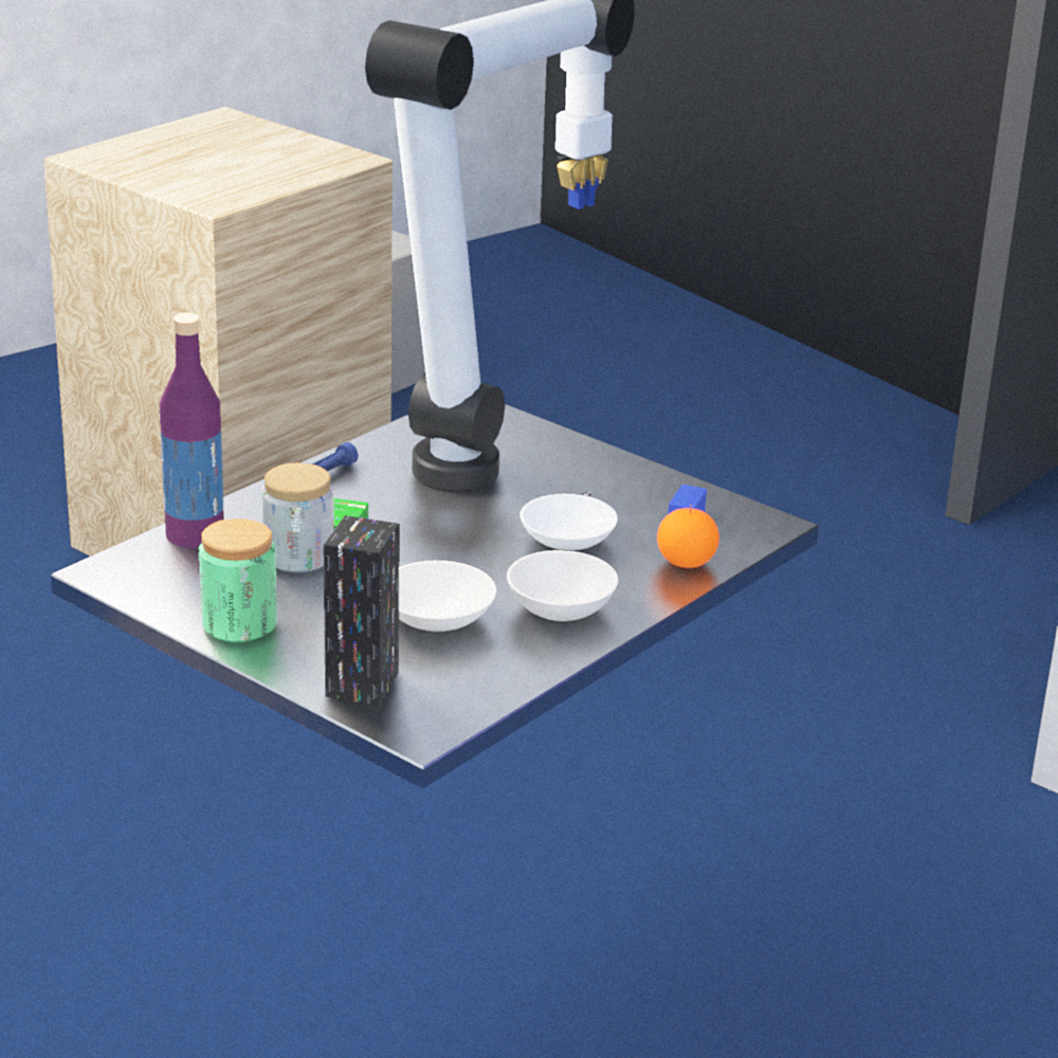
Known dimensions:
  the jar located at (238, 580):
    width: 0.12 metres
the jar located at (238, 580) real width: 0.12 metres.
